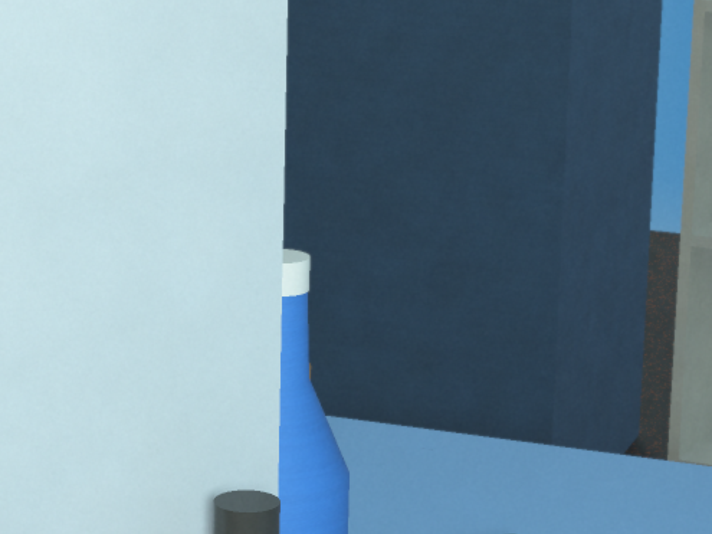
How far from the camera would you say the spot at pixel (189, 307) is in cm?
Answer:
119
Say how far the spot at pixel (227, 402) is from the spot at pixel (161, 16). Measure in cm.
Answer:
18
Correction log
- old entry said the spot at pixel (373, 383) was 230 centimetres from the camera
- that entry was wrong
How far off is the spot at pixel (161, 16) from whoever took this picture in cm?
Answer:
115
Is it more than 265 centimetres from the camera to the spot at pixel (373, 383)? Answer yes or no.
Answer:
yes
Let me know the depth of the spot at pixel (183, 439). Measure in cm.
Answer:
121
